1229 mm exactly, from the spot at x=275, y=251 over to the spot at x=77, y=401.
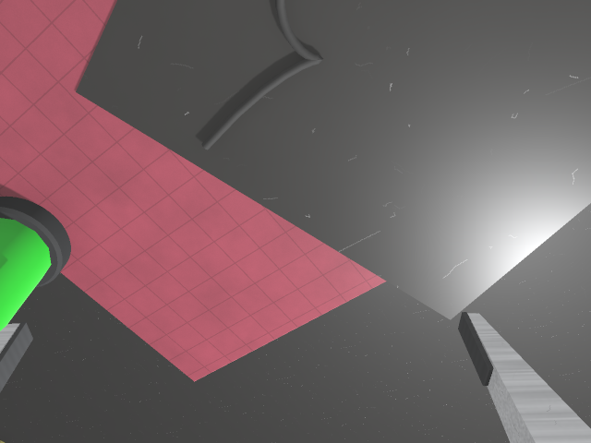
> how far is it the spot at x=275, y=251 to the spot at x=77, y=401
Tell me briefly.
The distance from the spot at x=275, y=251 to the spot at x=77, y=401 is 1229 mm.
